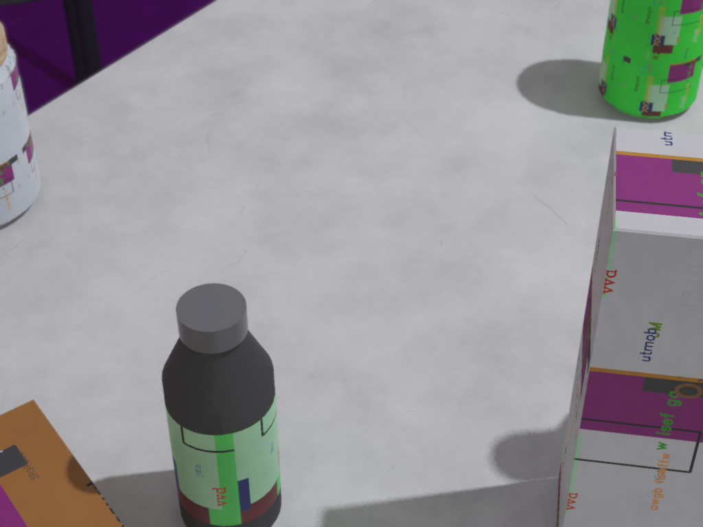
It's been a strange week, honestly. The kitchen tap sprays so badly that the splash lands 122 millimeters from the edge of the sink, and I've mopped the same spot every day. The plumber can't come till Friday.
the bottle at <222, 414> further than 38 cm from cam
yep
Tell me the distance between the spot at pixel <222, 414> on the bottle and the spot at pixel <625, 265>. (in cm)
19 cm
